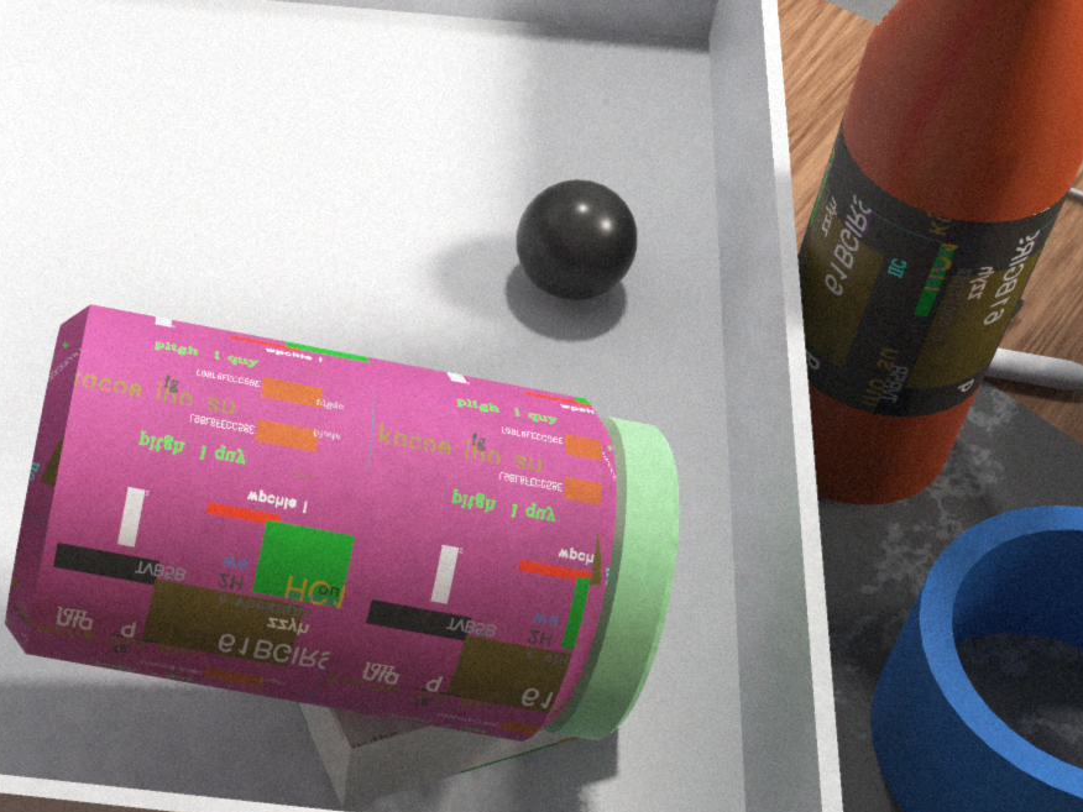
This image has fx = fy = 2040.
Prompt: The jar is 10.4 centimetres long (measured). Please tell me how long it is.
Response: 10.4 centimetres

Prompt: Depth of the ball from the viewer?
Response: 44.4 centimetres

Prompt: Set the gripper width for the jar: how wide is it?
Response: 5.8 centimetres

